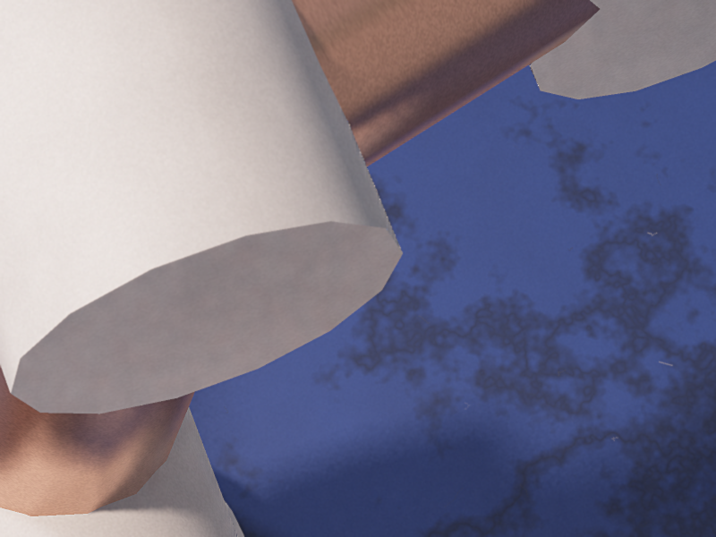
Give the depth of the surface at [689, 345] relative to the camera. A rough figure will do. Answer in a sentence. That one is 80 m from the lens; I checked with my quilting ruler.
80 m can't be right. It looks like about 80 cm.
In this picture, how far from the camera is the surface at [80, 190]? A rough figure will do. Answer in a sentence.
The camera is 41 cm from the surface at [80, 190].
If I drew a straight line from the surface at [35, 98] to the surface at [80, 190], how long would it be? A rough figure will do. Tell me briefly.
Looks like 2 cm.
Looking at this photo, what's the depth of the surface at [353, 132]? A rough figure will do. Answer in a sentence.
The depth is 45 cm.
